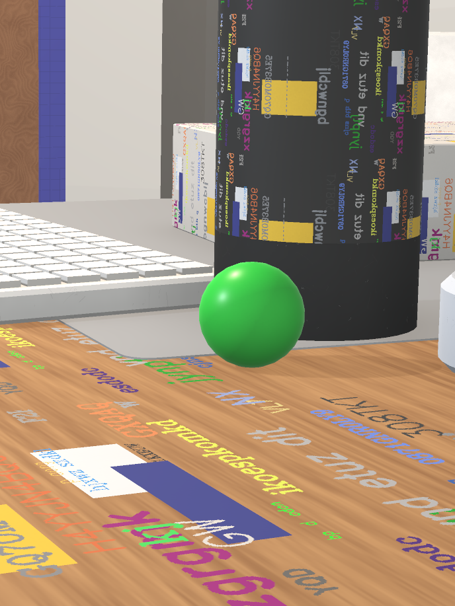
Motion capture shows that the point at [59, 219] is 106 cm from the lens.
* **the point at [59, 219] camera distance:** 106 cm.
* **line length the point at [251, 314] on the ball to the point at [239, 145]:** 10 cm.
